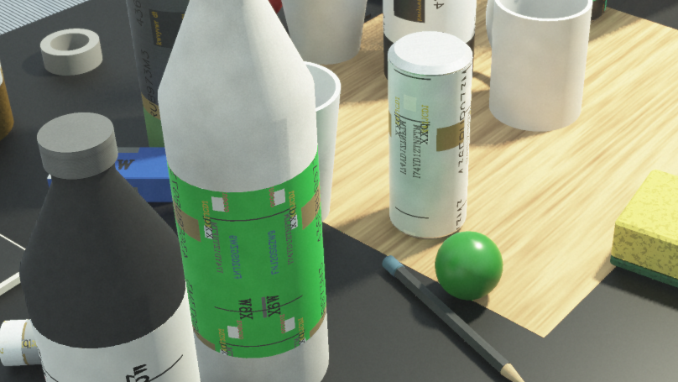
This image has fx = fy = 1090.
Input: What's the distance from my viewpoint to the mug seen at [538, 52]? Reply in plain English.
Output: Roughly 79.7 cm from the viewpoint.
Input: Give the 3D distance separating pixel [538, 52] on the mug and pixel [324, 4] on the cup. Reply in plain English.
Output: 19.1 cm
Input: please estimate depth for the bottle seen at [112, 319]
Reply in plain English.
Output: Around 46.8 cm.
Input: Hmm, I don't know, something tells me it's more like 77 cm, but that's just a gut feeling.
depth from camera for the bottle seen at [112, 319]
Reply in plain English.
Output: 46.8 cm or so.
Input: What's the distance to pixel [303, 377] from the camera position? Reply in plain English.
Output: It's roughly 61.5 cm from the lens.
